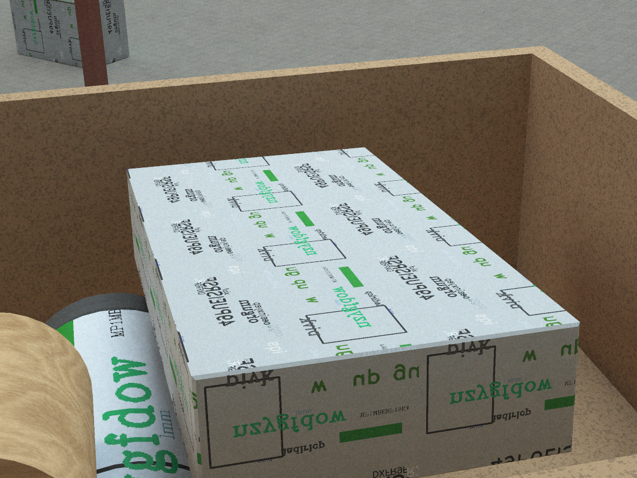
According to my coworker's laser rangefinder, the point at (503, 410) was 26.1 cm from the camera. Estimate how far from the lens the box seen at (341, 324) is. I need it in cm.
About 26.1 cm
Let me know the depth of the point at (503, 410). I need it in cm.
26.1 cm
